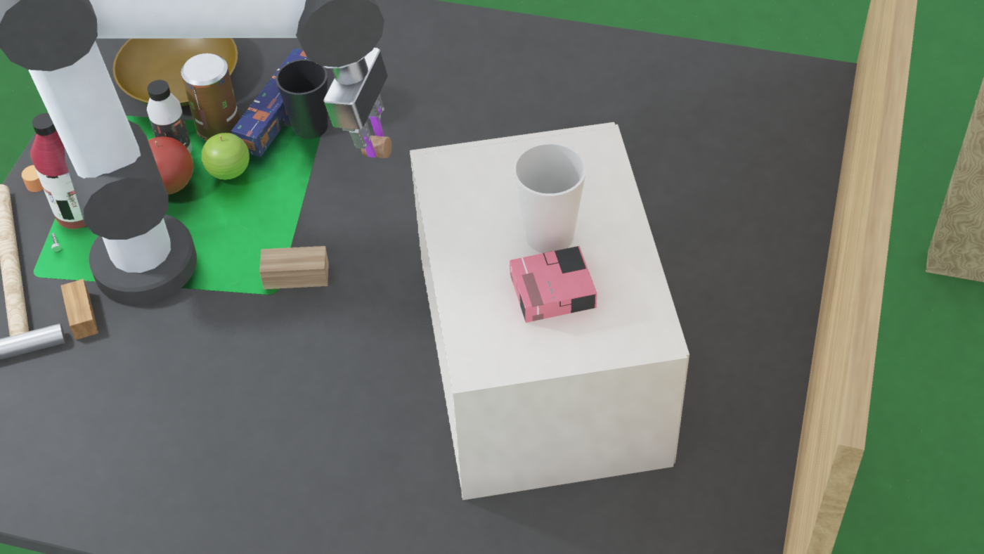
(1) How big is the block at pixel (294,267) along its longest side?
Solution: Estimated 9 cm.
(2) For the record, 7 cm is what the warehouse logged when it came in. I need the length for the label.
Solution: 7 cm end to end.
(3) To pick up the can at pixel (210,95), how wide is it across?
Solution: 5 cm
